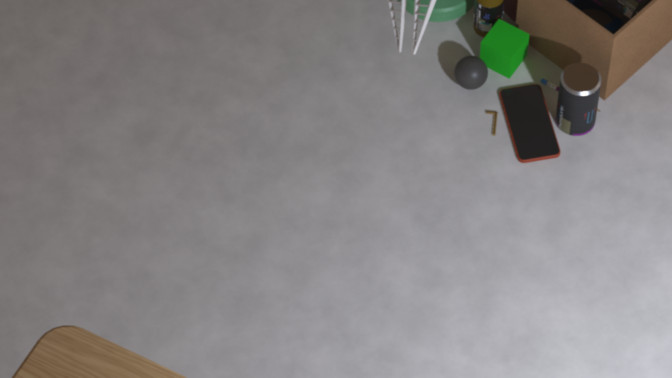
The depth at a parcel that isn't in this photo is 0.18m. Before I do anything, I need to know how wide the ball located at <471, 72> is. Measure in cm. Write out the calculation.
Depth ≈ 366.1 cm
Edge pixels: (456, 65), (485, 80)
Size in the image = √((485 − 456)² + (80 − 65)²) = 33 px
Focal length ≈ 2220 px
Physical size = depth × size in the image / focal length = 366.1 × 33 / 2220 = 5.4 cm
